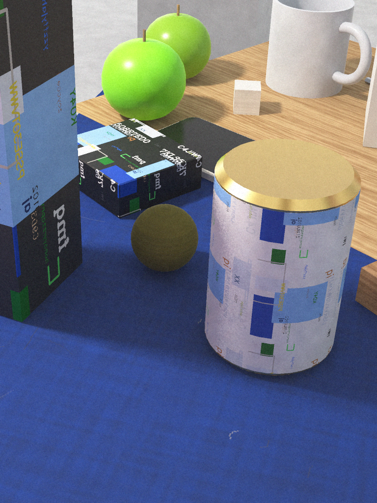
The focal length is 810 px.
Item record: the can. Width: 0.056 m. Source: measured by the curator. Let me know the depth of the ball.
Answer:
Around 0.384 m
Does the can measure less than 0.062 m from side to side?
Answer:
Yes
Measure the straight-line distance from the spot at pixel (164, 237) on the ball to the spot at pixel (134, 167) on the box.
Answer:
Around 0.081 m
